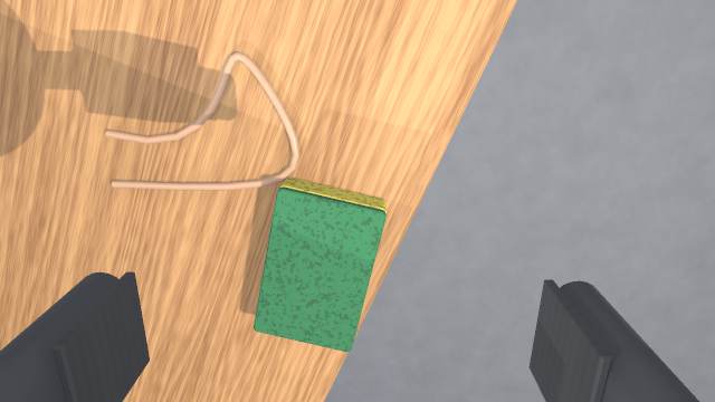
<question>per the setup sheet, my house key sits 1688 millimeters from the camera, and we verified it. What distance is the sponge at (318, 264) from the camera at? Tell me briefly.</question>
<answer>314 millimeters, roughly.</answer>
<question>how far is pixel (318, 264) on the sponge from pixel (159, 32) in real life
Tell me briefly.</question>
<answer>My estimate is 186 millimeters.</answer>
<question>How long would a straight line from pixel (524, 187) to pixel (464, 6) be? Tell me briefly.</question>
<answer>Looks like 823 millimeters.</answer>
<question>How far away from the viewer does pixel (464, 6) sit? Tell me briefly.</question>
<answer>Estimated at 283 millimeters.</answer>
